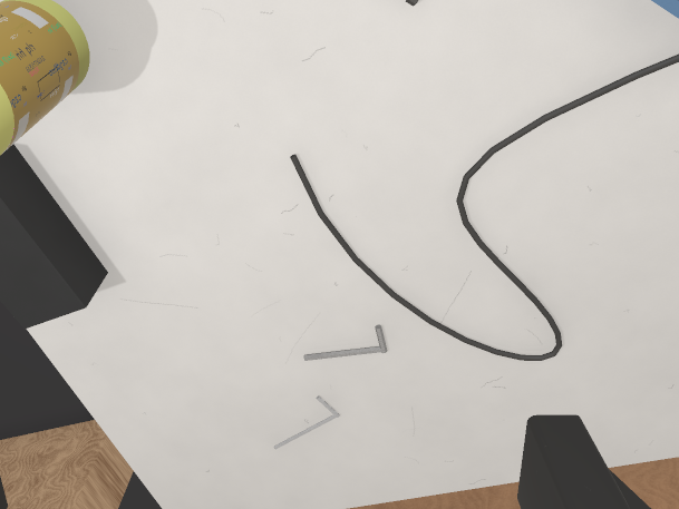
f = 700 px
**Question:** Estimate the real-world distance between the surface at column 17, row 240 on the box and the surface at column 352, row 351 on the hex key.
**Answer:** roughly 0.222m

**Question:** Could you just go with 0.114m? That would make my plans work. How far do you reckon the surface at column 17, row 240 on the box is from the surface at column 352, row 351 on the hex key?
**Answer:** Roughly 0.222m.

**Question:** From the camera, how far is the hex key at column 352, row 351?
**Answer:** 0.474m, roughly.

